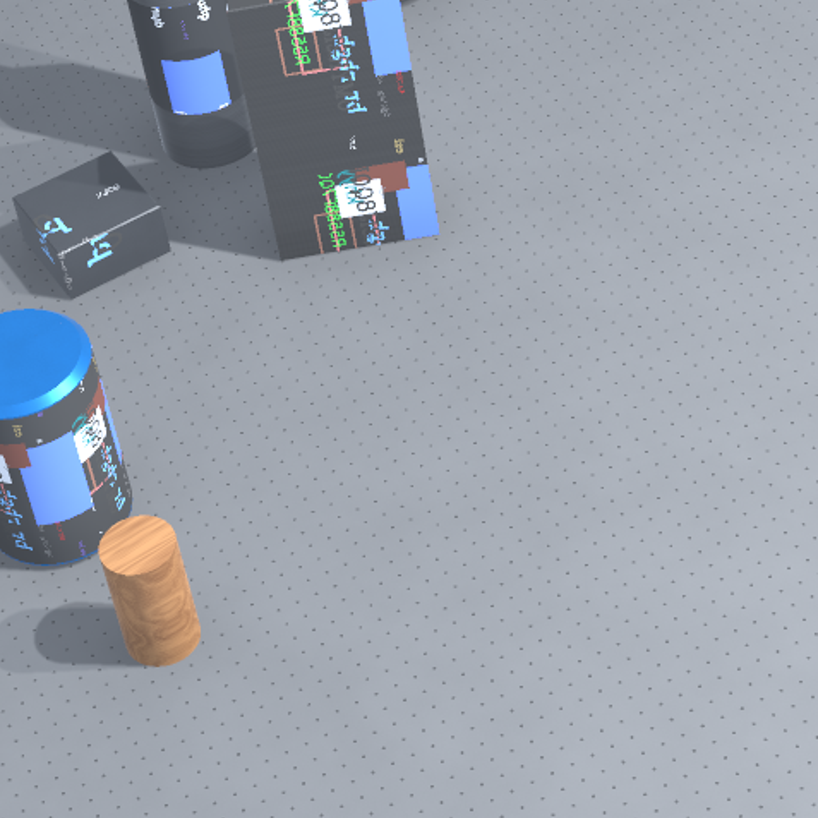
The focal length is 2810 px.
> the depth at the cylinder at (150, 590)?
1.28m
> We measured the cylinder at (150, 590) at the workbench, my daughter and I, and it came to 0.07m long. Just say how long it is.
0.07m
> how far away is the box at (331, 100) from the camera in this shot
1.41m
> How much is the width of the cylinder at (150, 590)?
0.03m
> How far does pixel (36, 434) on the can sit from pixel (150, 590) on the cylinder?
0.09m
